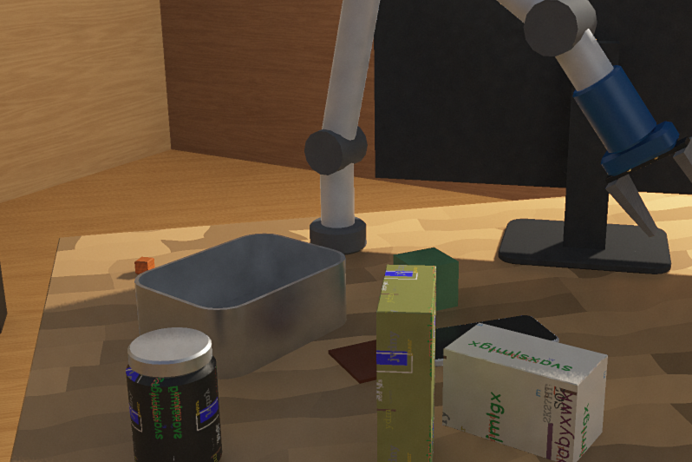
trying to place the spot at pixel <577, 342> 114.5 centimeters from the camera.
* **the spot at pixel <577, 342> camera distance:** 102.8 centimeters
